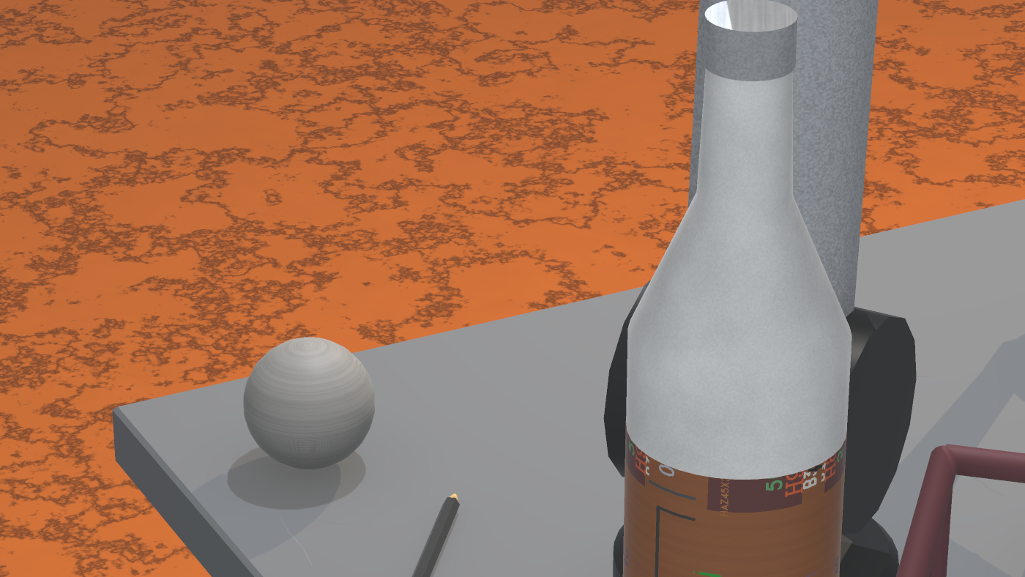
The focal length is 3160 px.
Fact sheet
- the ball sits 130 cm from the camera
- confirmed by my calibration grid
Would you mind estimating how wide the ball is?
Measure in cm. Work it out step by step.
Distance = 130.0 cm (your figure)
Edges: (262, 449), (355, 356)
Span in pixels = √((355 − 262)² + (449 − 356)²) = 132 px
Actual span = distance × span in pixels ÷ focal length = 130.0 × 132 ÷ 3160 = 5.4 cm
